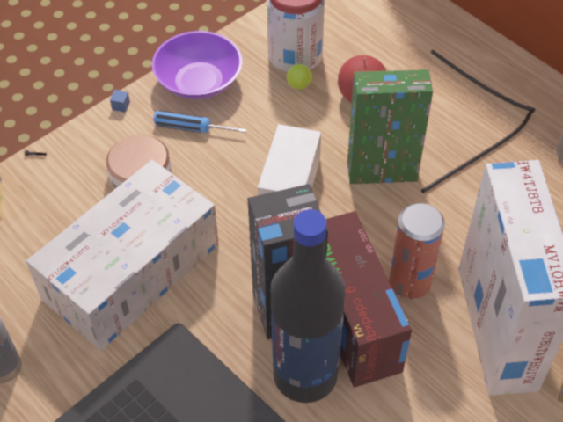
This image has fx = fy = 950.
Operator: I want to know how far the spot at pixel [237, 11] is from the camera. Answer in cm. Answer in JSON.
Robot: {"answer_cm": 238.2}
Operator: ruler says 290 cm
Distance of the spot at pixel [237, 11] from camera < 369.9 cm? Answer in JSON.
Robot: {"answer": true}
